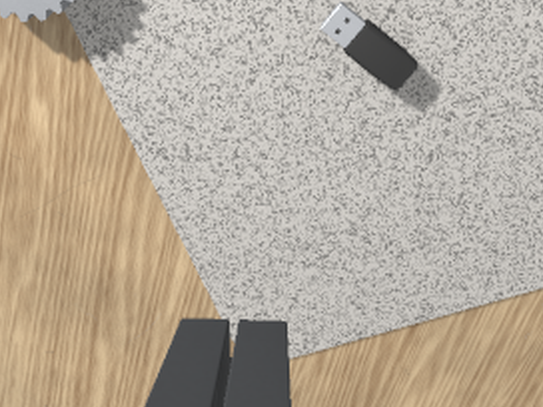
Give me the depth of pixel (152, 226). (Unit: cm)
34.3 centimeters
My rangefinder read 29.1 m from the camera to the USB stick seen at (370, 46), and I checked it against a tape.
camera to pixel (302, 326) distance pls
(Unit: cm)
36.4 centimeters
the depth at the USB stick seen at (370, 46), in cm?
That 29.1 m doesn't fit this picture. I'd estimate 29.1 centimeters.
